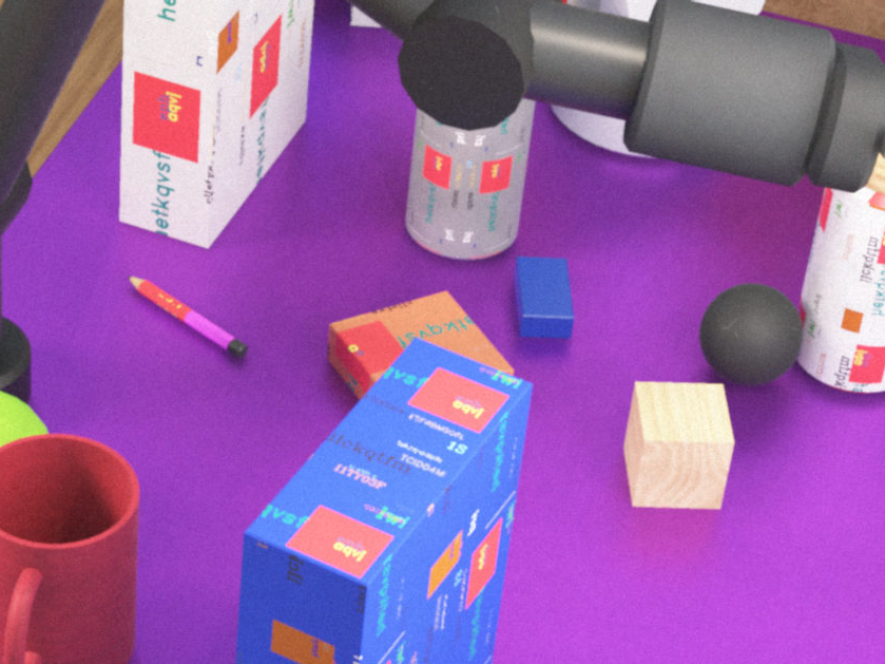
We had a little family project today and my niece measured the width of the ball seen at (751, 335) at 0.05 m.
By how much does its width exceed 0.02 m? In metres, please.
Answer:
0.03 m
